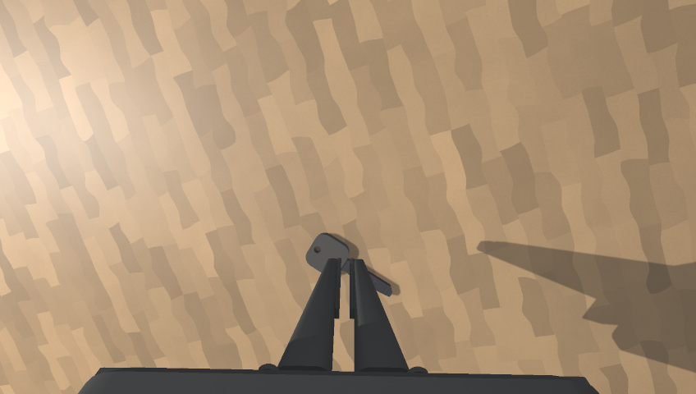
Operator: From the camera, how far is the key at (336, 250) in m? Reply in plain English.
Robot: Close to 0.188 m.
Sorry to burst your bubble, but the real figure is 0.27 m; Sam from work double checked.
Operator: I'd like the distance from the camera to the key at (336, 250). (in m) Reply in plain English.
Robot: 0.27 m from the camera.
